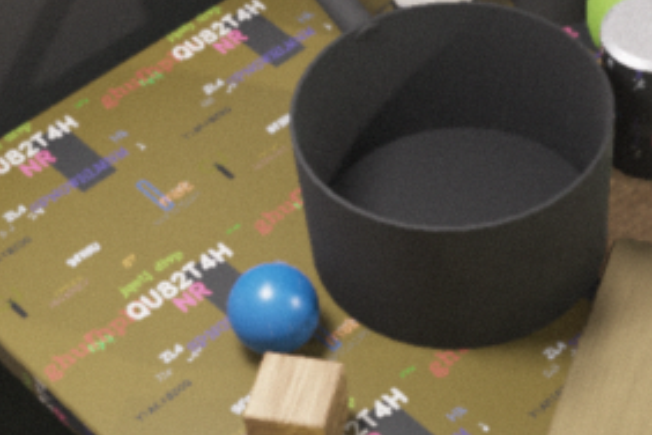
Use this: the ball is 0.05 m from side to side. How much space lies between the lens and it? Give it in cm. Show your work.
Physical size = 5.0 cm (from the question)
Endpoints: (227, 308), (317, 308)
Apparent size = 317 - 227 = 90 px
Focal length: about 2000 px
Depth = focal length * physical size / apparent size = 2000 * 5.0 / 90 = 111.1 cm
